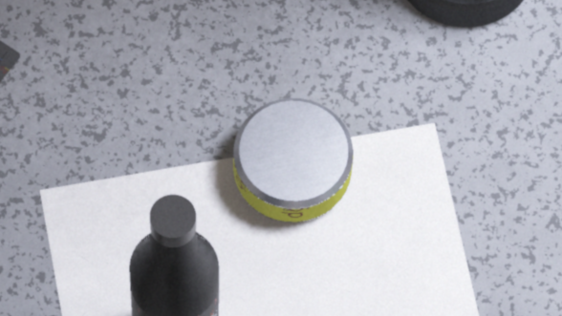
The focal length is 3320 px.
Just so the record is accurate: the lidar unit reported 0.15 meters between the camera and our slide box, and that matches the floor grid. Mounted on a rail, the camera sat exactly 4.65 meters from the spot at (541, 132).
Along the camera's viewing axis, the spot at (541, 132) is 4.65 meters out.
